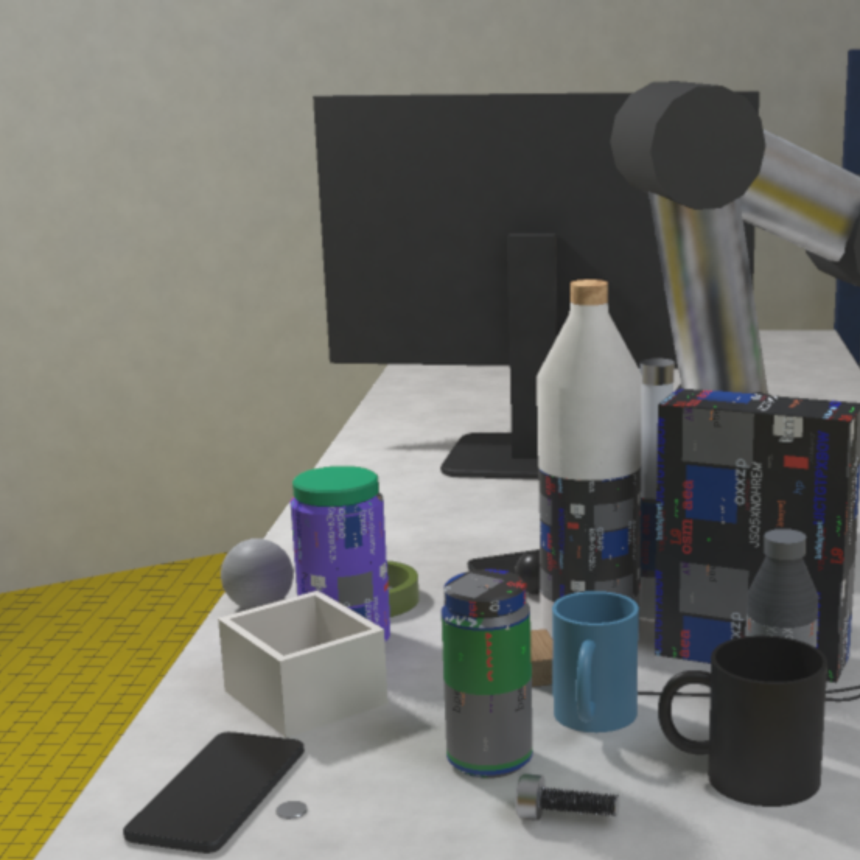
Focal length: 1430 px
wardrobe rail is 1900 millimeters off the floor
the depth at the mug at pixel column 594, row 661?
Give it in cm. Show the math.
True size ≈ 11.0 cm
Edges: (594, 591), (594, 731)
Apparent size = 731 − 591 = 140 px
Distance from the camera = focal length × true size / apparent size = 1430 × 11.0 / 140 = 112.4 cm
